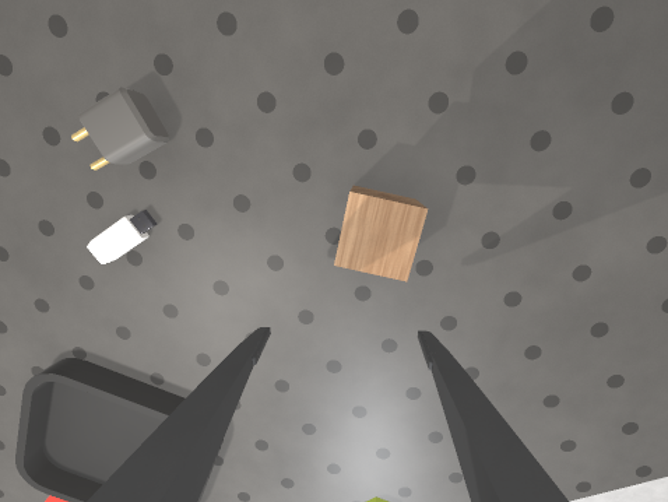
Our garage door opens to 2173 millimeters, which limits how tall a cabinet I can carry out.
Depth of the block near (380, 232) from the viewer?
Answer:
158 millimeters
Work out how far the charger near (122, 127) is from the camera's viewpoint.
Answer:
178 millimeters
